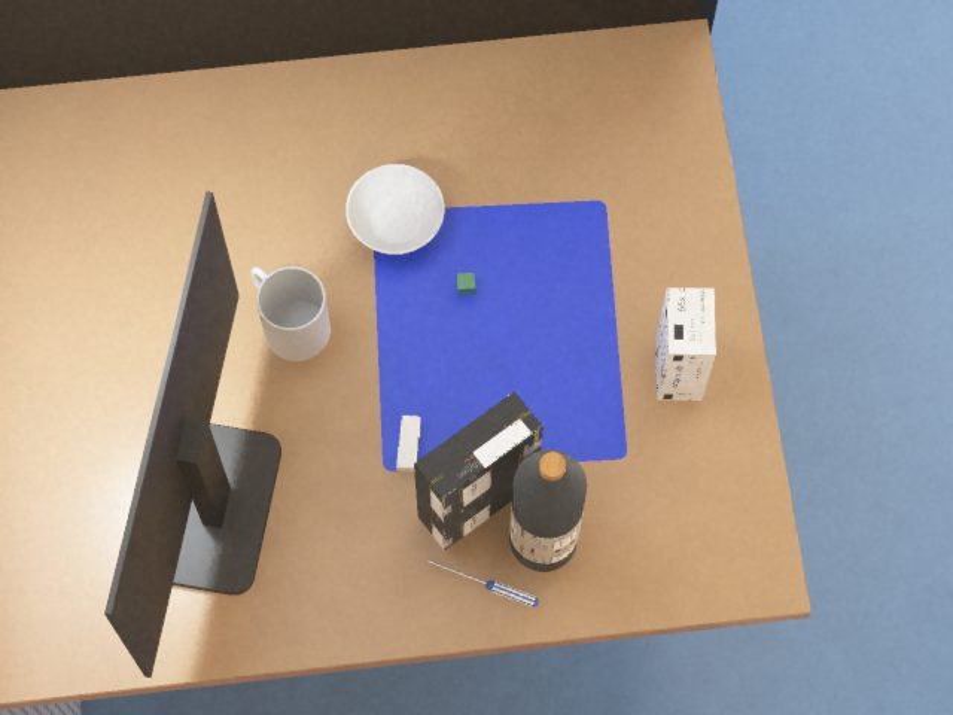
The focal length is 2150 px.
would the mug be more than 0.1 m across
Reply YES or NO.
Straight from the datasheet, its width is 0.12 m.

YES

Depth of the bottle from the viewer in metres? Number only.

3.4

